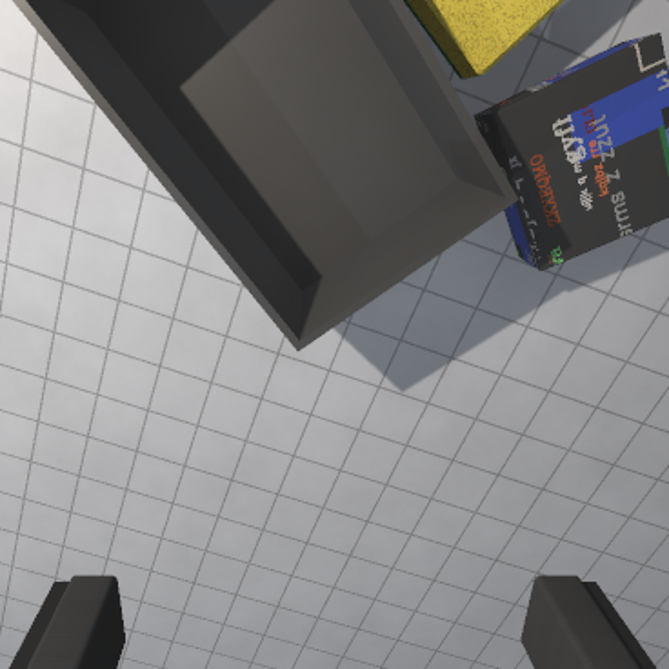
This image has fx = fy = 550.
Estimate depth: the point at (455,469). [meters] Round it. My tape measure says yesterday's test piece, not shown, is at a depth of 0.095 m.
Maybe 0.4 m.

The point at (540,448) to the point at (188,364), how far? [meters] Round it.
roughly 0.25 m

